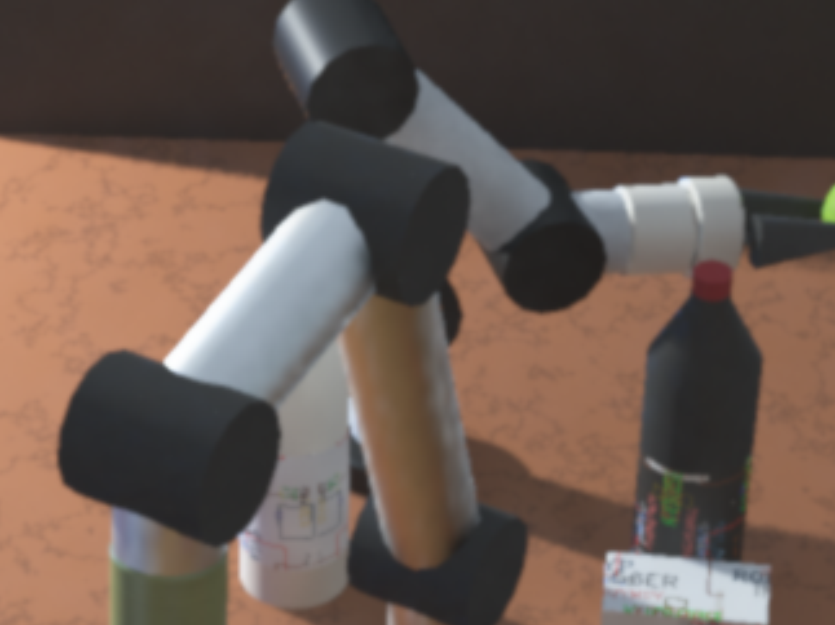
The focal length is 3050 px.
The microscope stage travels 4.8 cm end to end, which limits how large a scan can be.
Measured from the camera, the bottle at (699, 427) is 229 cm away.
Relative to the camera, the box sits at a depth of 233 cm.
